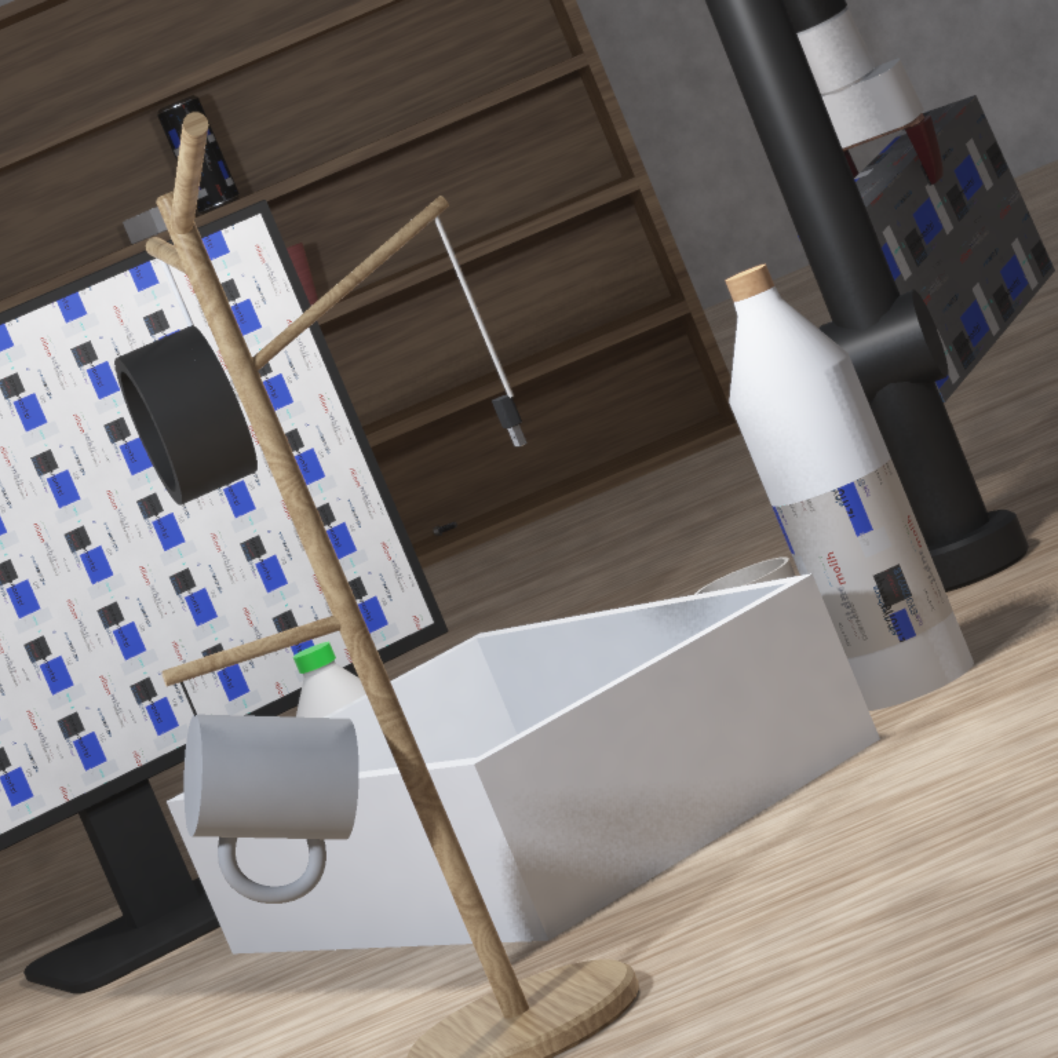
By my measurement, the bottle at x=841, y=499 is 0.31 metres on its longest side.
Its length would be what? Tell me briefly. 0.31 metres, as you mentioned.
